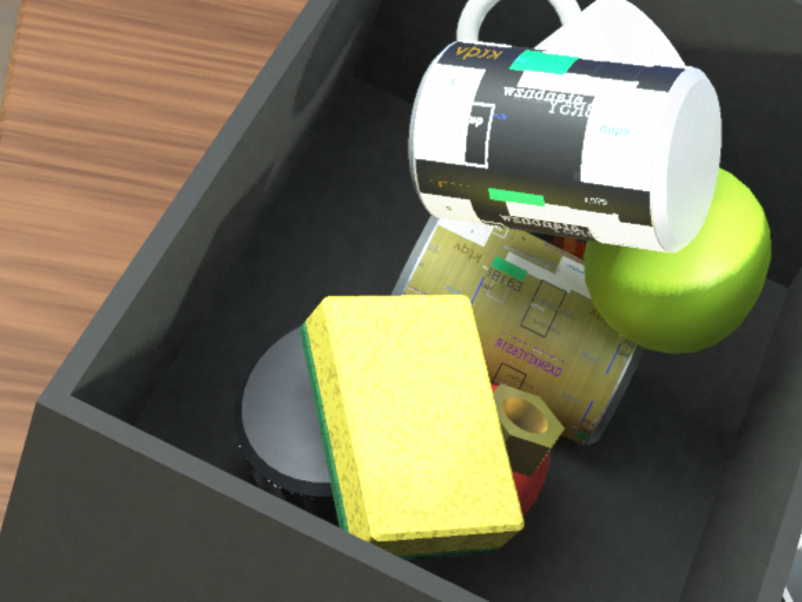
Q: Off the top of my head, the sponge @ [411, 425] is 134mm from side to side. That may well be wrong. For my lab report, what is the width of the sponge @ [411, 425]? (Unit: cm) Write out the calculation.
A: Depth ≈ 88.5 cm
Opposite edges: (322, 443), (495, 407)
Apparent size = √((495 - 322)² + (443 - 407)²) = 177 px
Focal length ≈ 2290 px
Actual size = depth × apparent size / focal length = 88.5 × 177 / 2290 = 6.8 cm
